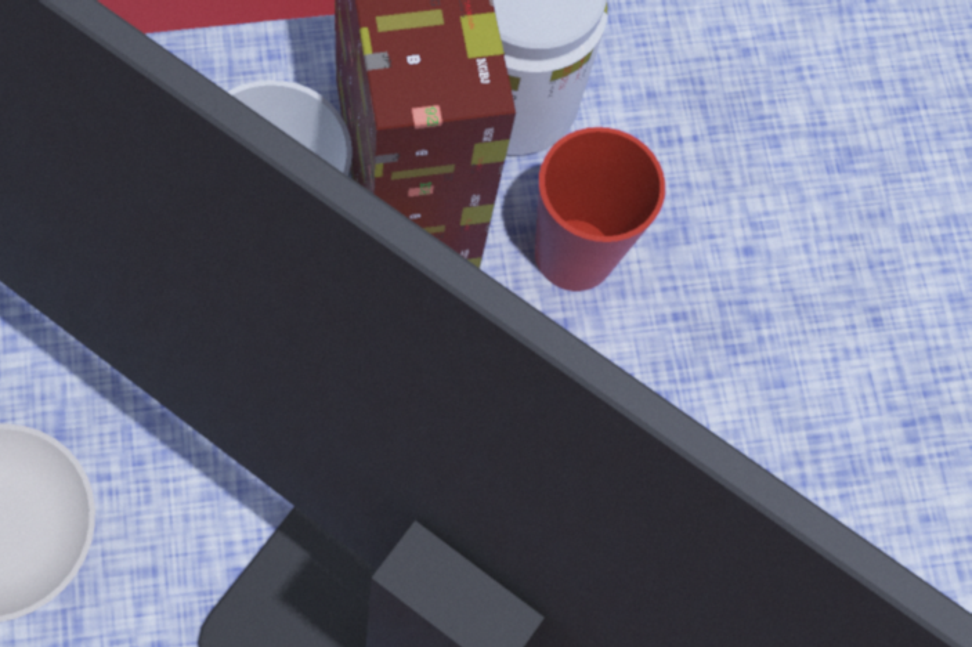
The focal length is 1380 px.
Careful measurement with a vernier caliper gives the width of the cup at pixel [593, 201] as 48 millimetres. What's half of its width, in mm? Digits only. 24
